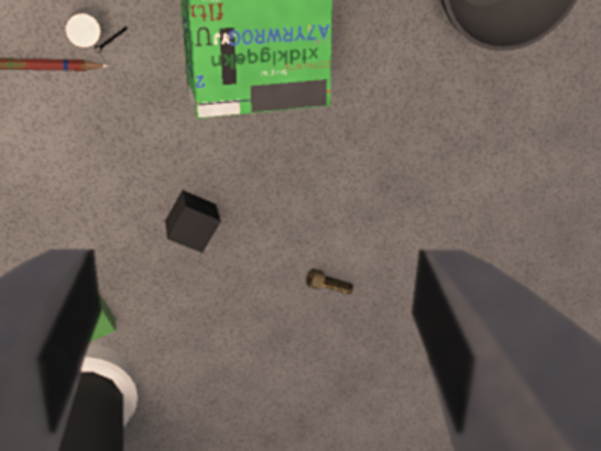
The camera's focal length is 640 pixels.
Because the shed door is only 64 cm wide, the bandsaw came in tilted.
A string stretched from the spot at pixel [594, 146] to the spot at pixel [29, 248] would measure 46 cm.
